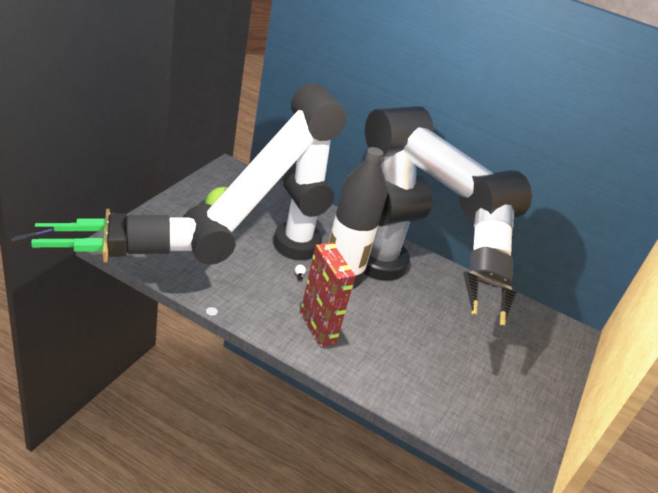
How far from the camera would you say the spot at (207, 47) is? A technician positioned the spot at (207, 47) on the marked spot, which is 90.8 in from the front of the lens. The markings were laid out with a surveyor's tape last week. 90.8 in
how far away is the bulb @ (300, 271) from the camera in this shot ~53.6 in
